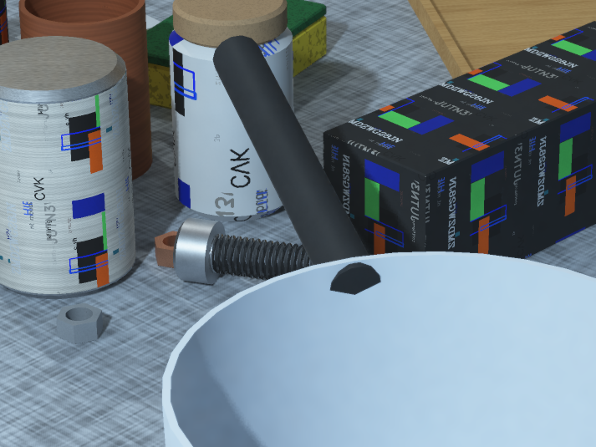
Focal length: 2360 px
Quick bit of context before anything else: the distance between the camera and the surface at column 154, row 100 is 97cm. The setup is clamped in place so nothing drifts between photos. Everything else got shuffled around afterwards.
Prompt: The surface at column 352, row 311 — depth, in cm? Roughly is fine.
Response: The distance between the lens and the surface at column 352, row 311 is 68cm.

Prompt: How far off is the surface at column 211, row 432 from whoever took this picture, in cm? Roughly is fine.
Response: Relative to the camera, the surface at column 211, row 432 sits at a depth of 66cm.

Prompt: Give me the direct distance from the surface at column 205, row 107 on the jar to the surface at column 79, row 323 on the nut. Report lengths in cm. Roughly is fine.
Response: In the real scene, the surface at column 205, row 107 on the jar and the surface at column 79, row 323 on the nut are separated by 10cm, point to point.

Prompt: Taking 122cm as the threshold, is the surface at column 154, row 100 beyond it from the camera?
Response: no

